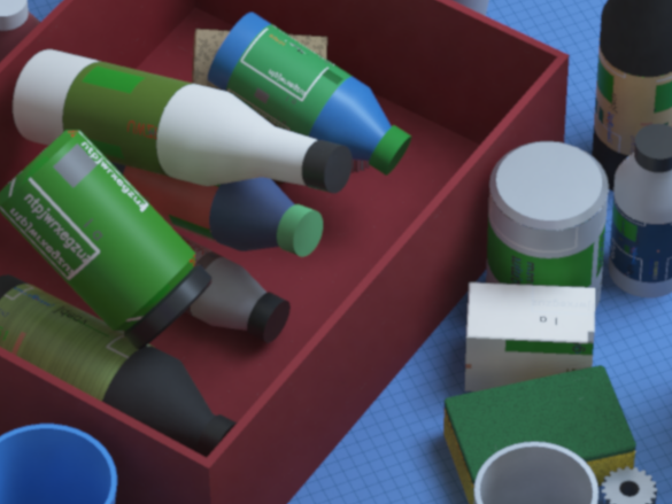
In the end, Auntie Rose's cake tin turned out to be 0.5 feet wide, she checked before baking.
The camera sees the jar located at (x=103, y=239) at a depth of 7.3 feet.
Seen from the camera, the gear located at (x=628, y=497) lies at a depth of 7.4 feet.
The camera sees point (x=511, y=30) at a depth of 7.8 feet.
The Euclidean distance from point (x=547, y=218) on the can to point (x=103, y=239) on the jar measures 0.9 feet.
